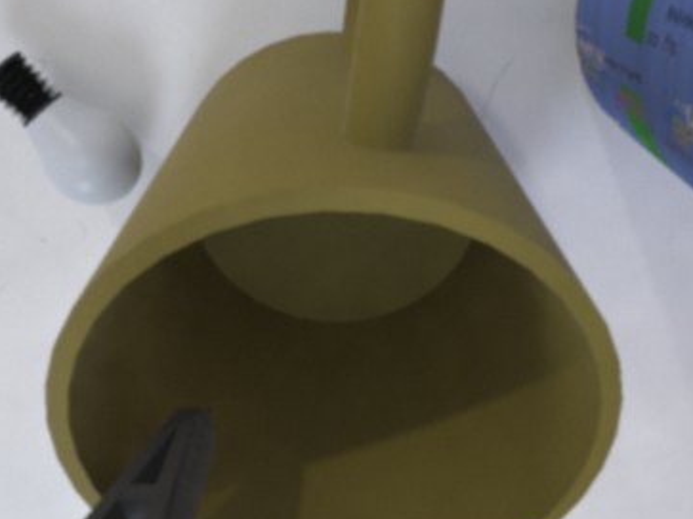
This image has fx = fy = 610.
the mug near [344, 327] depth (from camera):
7.1 inches
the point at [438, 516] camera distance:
4.7 inches
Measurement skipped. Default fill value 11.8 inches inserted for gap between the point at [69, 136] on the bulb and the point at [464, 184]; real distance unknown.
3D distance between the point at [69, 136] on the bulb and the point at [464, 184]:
3.9 inches
